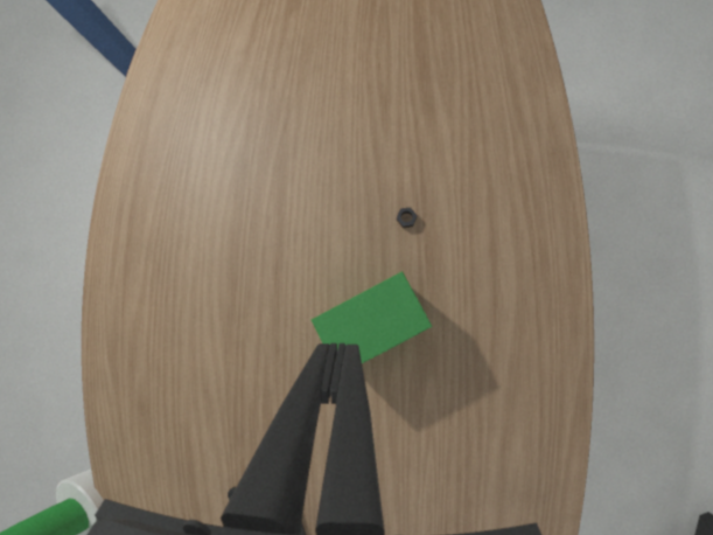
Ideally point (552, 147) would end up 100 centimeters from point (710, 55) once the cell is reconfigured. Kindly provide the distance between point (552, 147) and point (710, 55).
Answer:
158.2 centimeters
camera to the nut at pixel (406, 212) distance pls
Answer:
33.1 centimeters
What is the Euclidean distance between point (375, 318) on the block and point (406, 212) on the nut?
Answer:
11.1 centimeters
